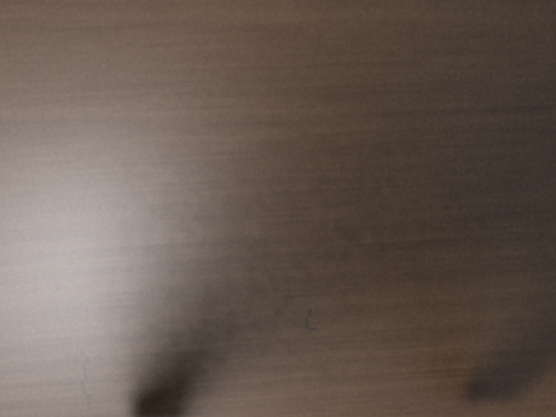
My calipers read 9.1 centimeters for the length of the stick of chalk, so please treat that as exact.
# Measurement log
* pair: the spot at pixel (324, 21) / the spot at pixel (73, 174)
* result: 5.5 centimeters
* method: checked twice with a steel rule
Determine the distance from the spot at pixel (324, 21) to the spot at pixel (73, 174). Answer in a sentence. I get 5.5 centimeters.
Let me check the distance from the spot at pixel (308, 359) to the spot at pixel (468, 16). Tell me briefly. 7.5 centimeters
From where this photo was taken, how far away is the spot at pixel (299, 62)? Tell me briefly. 11.7 centimeters.
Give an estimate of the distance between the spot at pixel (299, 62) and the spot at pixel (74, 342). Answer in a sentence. It comes to 7.2 centimeters.
